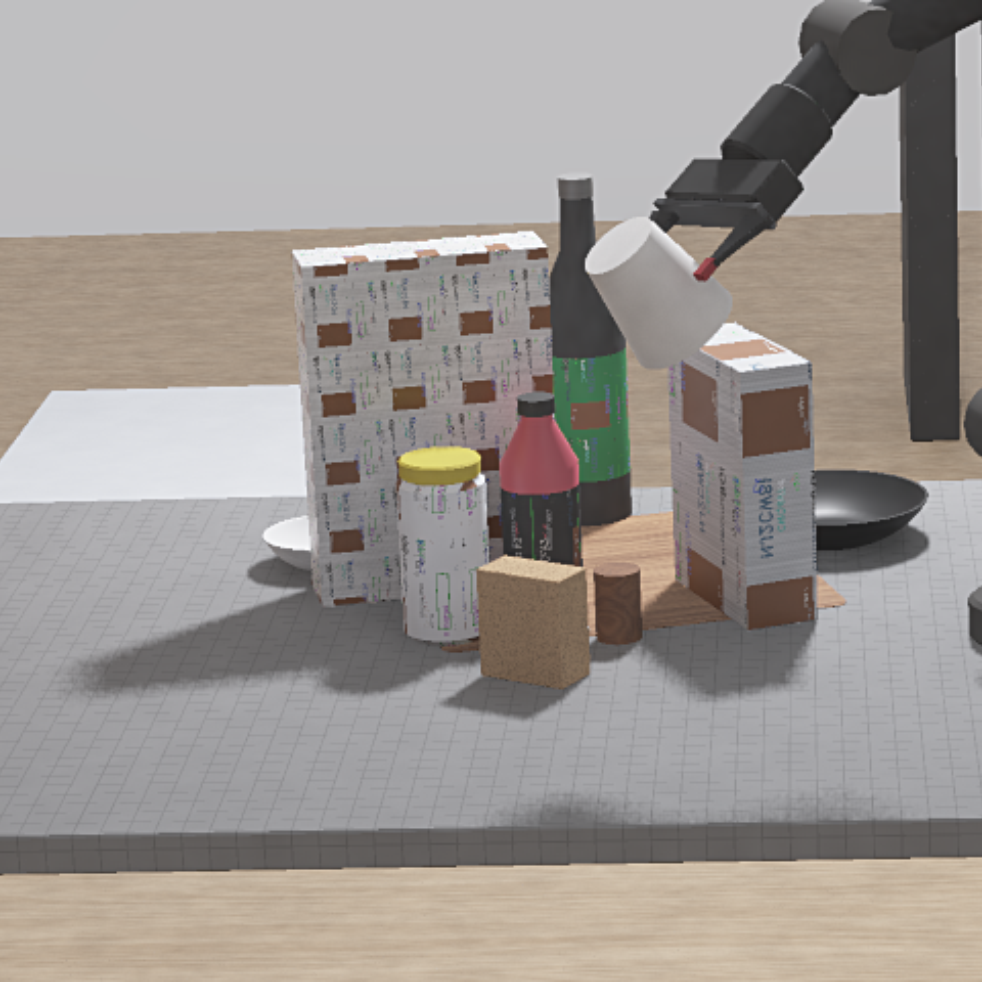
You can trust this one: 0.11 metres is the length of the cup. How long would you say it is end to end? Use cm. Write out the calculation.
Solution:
True size ≈ 11.0 cm (given)
Answer: 11.0 cm
